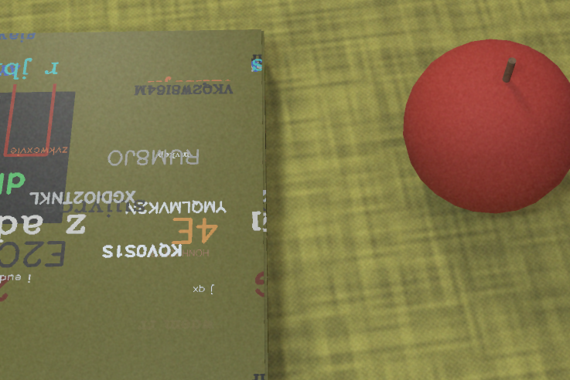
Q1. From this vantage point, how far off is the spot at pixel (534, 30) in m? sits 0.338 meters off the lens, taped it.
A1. 0.338

